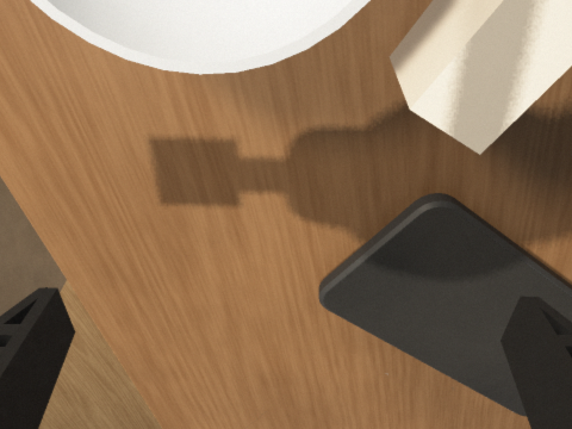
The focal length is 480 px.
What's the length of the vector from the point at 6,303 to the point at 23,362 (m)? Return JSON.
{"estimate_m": 0.638}
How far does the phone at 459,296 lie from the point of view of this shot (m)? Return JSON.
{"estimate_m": 0.203}
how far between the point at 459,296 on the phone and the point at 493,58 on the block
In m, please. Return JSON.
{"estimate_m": 0.118}
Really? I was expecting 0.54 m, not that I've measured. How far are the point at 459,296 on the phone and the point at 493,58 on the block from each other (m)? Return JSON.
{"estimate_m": 0.118}
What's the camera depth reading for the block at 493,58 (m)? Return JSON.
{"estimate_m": 0.112}
